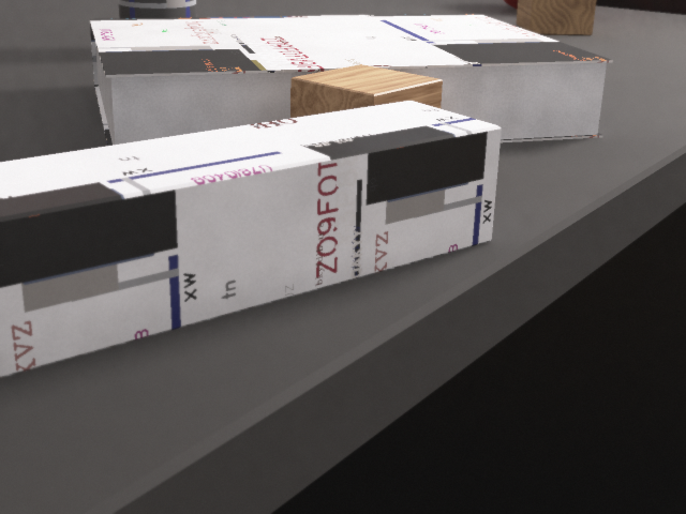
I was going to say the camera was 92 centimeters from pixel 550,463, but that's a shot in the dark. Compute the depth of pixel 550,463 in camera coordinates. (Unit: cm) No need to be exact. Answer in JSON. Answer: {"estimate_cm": 113}
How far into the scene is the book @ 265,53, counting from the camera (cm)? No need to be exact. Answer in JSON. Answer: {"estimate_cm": 41}
